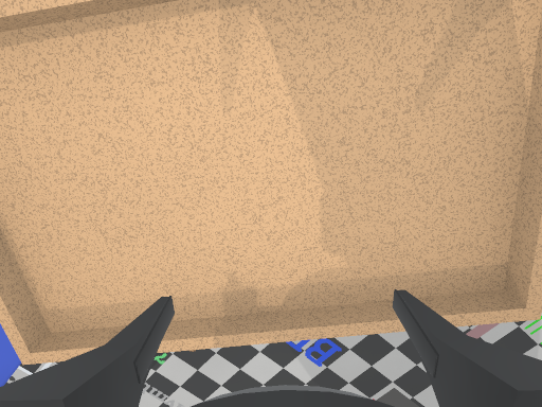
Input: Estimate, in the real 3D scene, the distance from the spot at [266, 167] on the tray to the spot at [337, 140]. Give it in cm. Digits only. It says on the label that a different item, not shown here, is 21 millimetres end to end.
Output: 3.5
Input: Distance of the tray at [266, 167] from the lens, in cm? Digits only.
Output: 14.1
